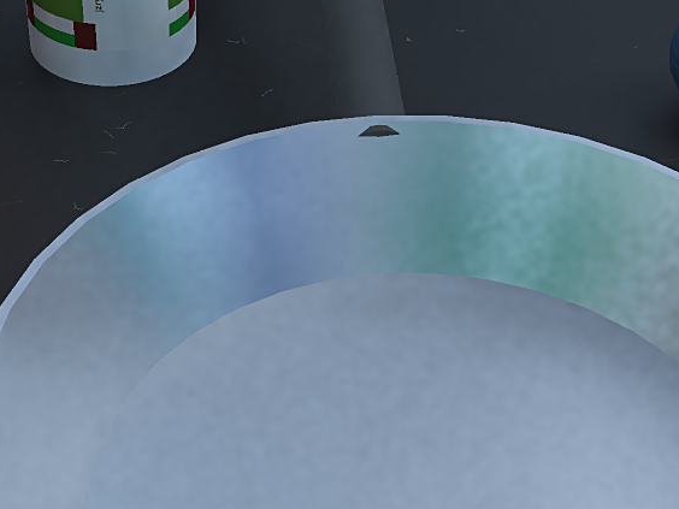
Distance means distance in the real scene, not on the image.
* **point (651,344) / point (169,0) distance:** 212 mm
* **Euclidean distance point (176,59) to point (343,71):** 100 mm
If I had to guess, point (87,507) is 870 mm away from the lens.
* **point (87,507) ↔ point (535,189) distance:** 169 mm
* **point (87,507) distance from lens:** 464 mm
